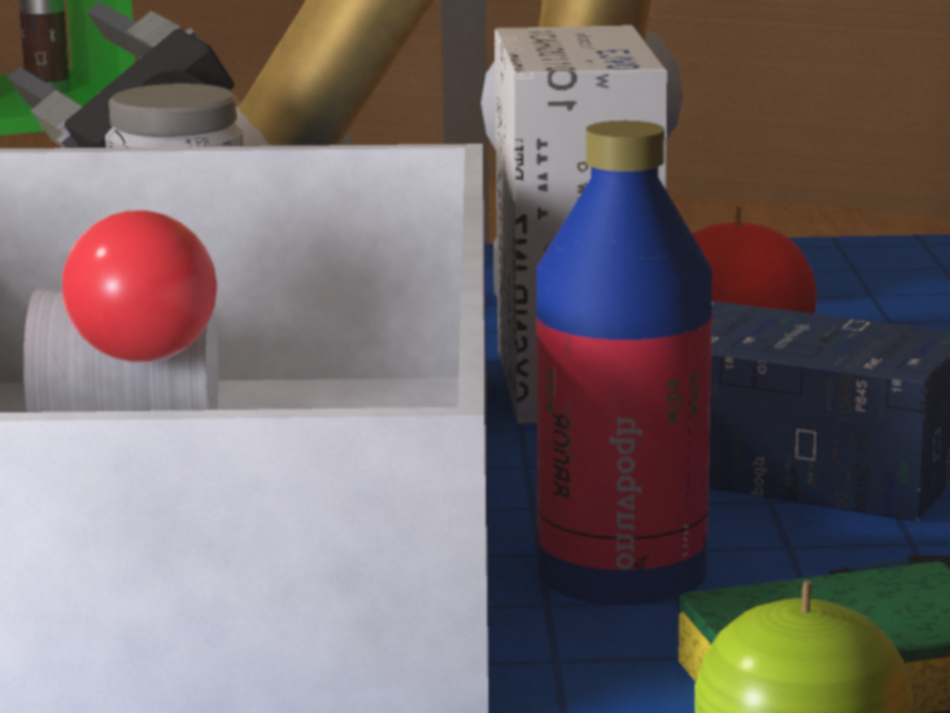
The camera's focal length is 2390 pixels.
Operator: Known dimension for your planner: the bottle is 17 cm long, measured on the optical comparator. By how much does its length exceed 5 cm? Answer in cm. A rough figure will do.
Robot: 12 cm
